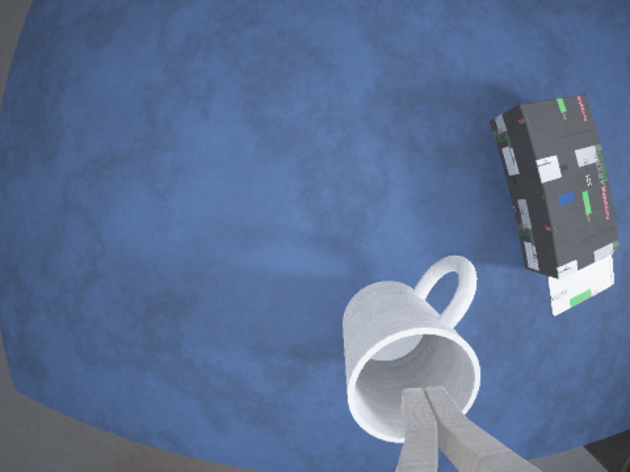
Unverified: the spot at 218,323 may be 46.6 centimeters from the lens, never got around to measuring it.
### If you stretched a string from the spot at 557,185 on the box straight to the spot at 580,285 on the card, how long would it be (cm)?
12.4 centimeters

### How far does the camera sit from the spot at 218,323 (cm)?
25.7 centimeters

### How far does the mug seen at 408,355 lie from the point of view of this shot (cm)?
24.1 centimeters

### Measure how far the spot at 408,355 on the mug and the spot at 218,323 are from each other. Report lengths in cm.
15.4 centimeters

